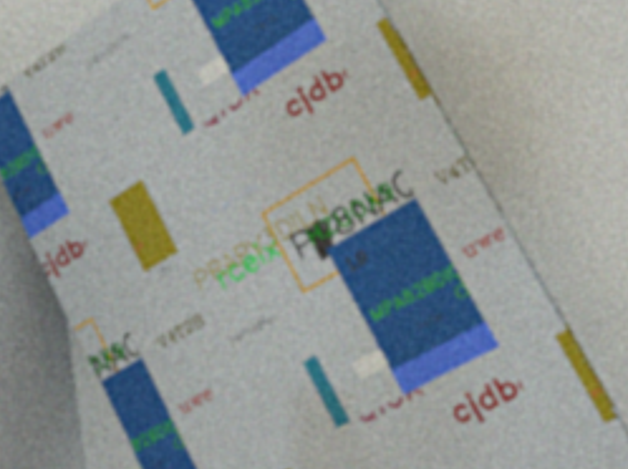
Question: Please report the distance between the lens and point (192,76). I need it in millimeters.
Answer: 244

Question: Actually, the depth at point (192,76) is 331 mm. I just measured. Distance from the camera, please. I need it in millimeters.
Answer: 331

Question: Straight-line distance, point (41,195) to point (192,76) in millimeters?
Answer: 83

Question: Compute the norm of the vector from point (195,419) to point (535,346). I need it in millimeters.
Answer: 134

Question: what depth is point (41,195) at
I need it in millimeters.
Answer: 352

